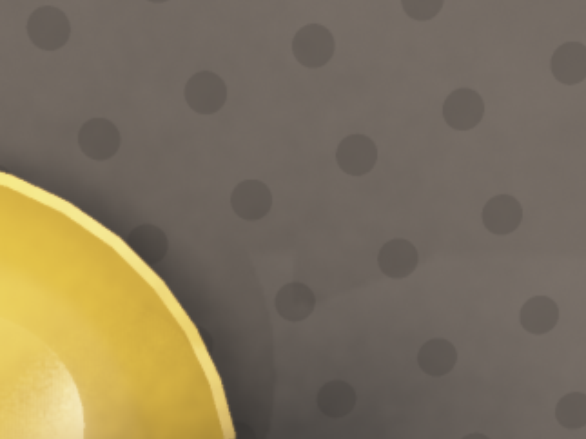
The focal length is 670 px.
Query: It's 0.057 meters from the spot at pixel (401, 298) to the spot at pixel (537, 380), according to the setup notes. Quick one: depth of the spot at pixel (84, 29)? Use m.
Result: The camera sees the spot at pixel (84, 29) at a depth of 0.21 meters.
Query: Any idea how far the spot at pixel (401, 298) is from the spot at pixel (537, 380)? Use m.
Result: Measured point to point, the spot at pixel (401, 298) and the spot at pixel (537, 380) are 0.057 meters apart.
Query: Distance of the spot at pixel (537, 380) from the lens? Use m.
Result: The depth of the spot at pixel (537, 380) is 0.236 meters.
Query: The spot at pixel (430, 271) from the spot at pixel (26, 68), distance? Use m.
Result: The Euclidean distance from the spot at pixel (430, 271) to the spot at pixel (26, 68) measures 0.149 meters.
